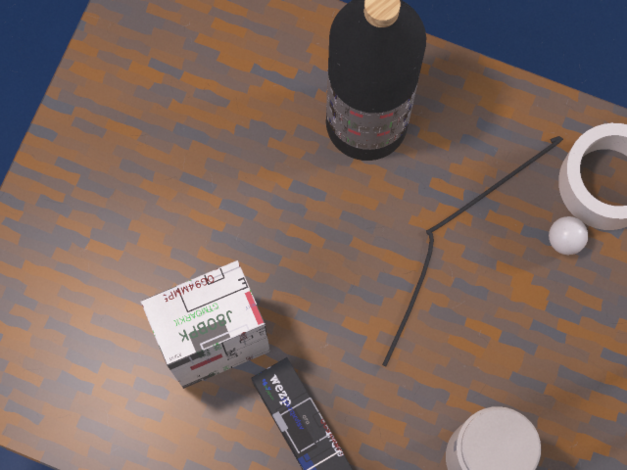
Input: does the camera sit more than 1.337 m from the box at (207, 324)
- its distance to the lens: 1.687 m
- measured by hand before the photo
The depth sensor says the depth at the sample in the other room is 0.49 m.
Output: yes
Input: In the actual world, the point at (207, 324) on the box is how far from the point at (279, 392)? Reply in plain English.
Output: The straight-line distance between the point at (207, 324) on the box and the point at (279, 392) is 0.205 m.
